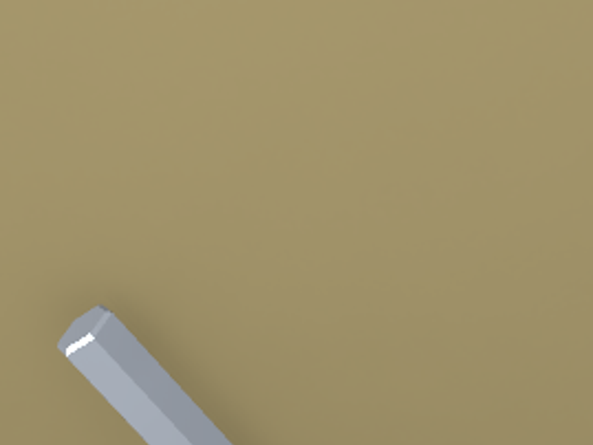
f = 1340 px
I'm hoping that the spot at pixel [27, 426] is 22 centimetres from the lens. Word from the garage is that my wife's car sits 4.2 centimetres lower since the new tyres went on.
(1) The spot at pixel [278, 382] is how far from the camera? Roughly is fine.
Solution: ~13 centimetres.
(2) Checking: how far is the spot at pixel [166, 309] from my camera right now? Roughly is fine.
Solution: ~13 centimetres.
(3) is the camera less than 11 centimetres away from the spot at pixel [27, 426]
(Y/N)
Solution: N.
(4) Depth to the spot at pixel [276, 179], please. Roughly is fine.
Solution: ~12 centimetres.
